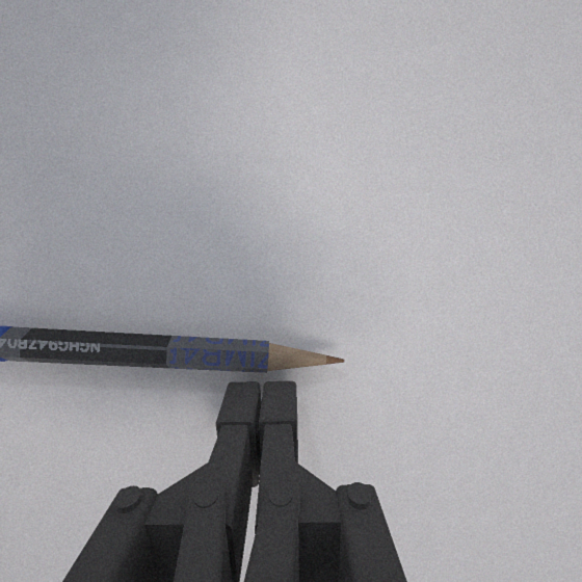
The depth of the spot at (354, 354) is 4 inches.
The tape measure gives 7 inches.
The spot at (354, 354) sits 7 inches from the camera.
